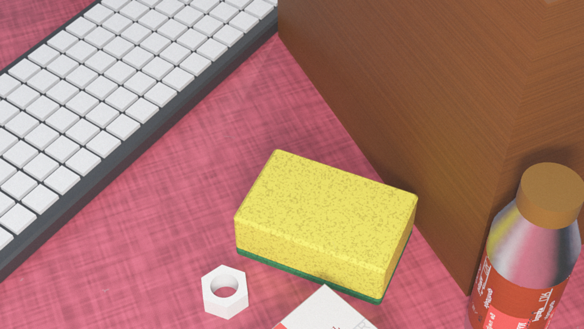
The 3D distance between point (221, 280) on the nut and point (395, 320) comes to 105 mm.
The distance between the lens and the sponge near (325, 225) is 511 mm.
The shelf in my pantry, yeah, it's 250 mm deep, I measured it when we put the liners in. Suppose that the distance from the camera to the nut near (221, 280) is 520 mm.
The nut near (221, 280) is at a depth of 520 mm.
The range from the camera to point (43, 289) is 524 mm.
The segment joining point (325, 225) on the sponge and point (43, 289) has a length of 173 mm.
